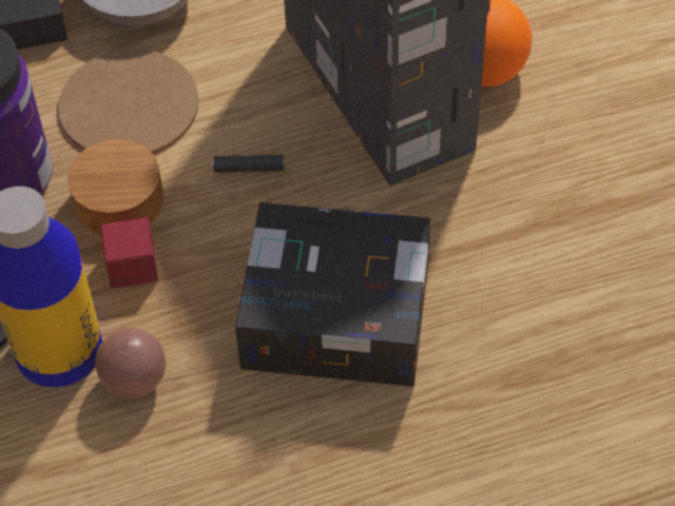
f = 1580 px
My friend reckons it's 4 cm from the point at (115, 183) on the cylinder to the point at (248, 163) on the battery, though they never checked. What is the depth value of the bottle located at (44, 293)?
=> 83 cm
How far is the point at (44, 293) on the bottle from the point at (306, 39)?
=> 29 cm
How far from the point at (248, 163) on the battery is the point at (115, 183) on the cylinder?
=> 8 cm
